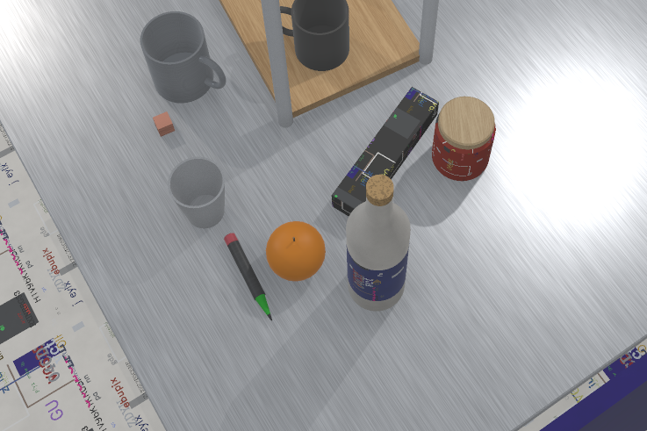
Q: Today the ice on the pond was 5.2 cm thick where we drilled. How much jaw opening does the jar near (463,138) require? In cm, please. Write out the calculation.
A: Depth ≈ 136.6 cm
Edge pixels: (434, 134), (493, 142)
Size in pixels = sqrt((493 - 434)^2 + (142 - 134)^2) = 60 px
Focal length ≈ 1030 px
Actual size = depth * size in pixels / focal length = 136.6 * 60 / 1030 = 8.0 cm
